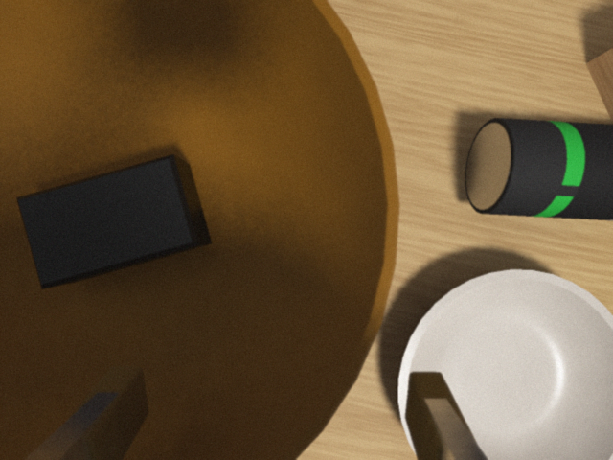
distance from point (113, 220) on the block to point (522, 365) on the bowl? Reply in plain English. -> Straight line: 15.6 cm.
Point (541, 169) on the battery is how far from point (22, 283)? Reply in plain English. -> It comes to 18.2 cm.
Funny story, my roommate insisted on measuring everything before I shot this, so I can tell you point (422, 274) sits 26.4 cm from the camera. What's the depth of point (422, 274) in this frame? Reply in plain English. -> 26.4 cm, as you mentioned.
